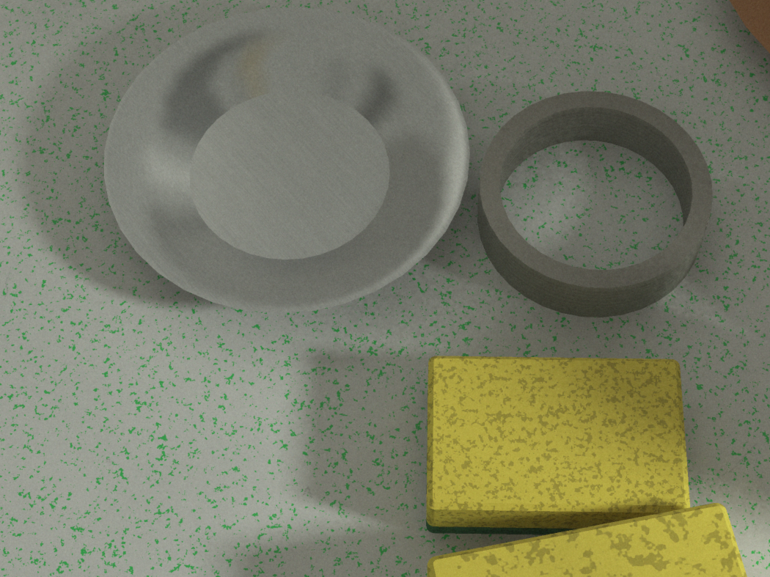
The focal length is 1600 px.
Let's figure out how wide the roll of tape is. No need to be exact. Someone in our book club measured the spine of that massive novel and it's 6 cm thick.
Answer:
9 cm
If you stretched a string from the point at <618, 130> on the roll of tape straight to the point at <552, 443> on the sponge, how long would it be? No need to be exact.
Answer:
15 cm
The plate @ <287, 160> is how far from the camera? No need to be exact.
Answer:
66 cm
